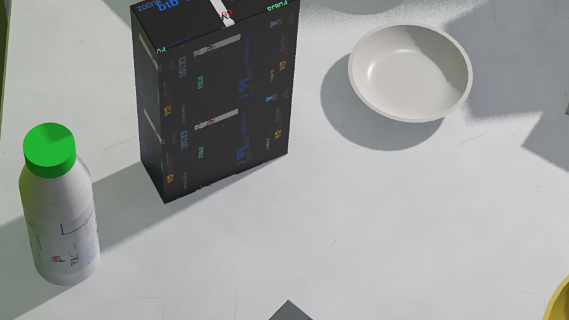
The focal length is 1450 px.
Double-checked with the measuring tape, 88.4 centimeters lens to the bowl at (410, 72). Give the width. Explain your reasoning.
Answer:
Depth = 88.4 cm (as stated)
Edge pixels: (348, 72), (472, 72)
Span in the image = 472 - 348 = 124 px
True span = depth * span in the image / focal length = 88.4 * 124 / 1450 = 7.6 cm
